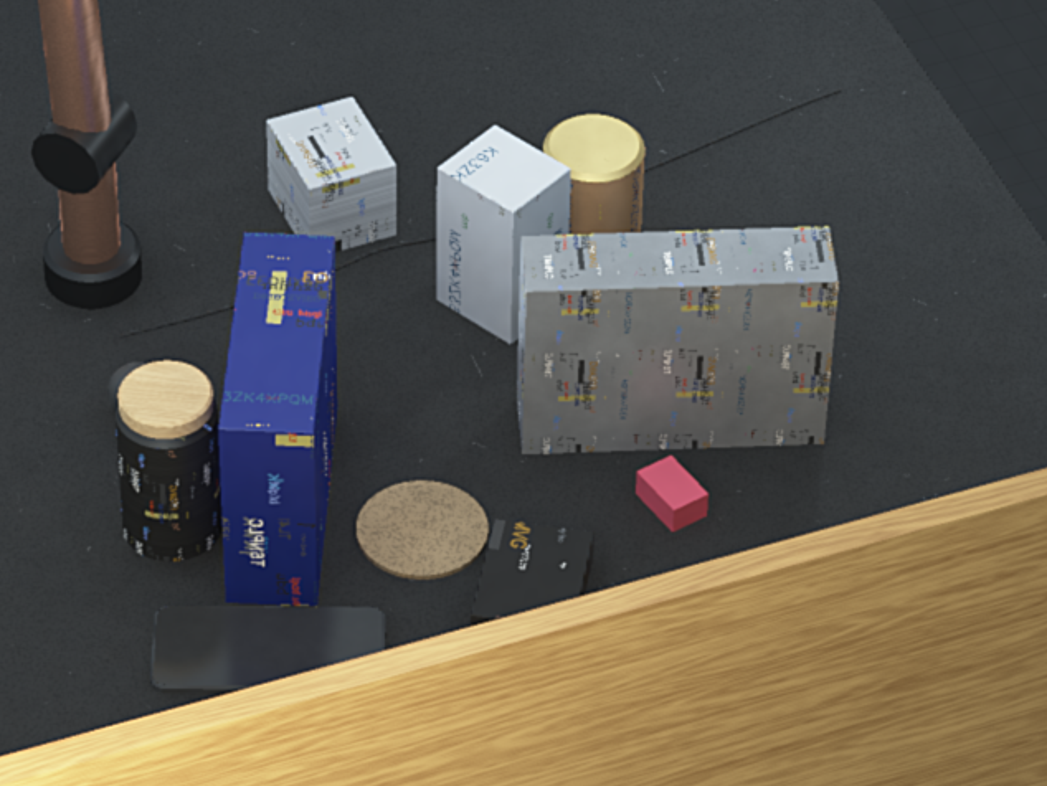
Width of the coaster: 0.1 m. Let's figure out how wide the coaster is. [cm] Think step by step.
Physical span = 10.0 cm (your figure)
There's nothing to calculate: the width is 10.0 cm.
